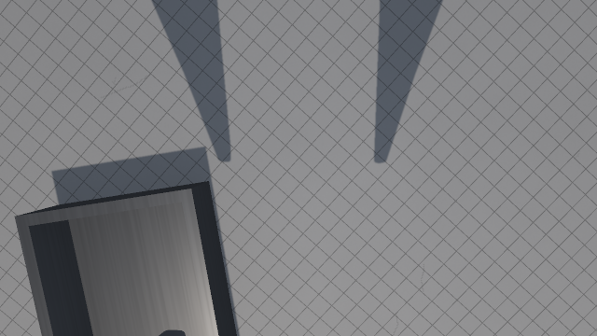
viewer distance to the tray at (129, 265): 6 in.
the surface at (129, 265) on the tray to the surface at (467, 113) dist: 7 in.
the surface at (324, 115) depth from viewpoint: 6 in.
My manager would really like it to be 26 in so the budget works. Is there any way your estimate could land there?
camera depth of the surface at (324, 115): 6 in.
